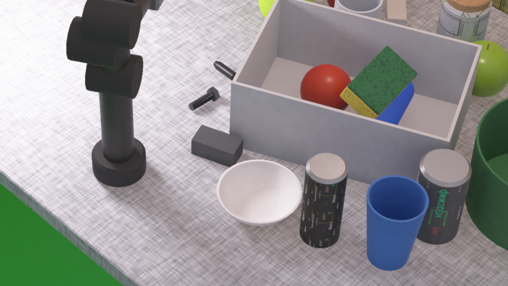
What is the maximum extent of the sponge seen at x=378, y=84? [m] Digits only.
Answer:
0.1
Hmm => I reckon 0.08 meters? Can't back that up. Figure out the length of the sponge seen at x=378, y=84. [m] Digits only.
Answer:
0.1
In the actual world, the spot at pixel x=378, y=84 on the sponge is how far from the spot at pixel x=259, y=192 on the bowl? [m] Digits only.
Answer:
0.22
